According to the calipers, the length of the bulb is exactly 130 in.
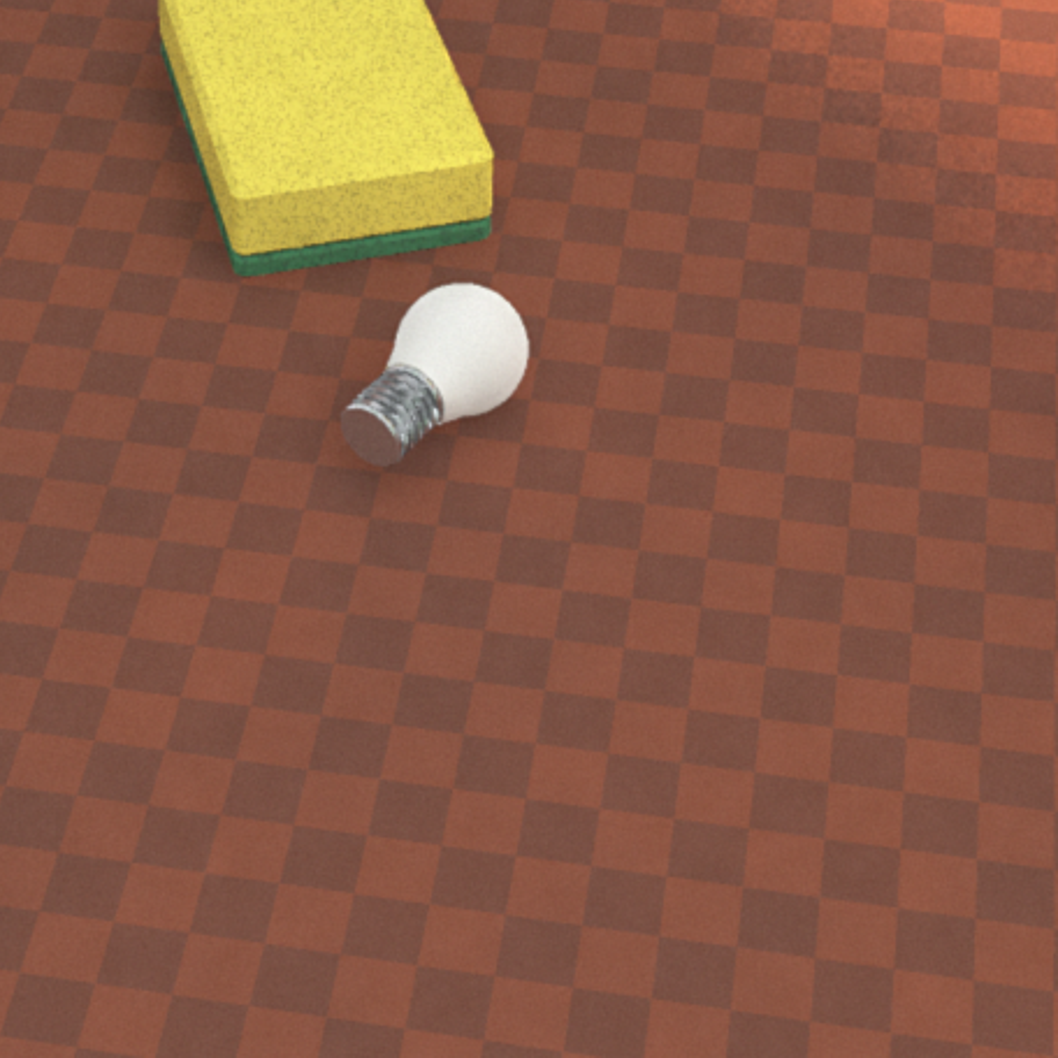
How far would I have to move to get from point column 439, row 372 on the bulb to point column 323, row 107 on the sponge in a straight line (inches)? around 3.8 in
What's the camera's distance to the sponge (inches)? around 27.6 in
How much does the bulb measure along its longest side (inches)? I think there's been a mix-up: it looks like 1.9 in, not 130 in.
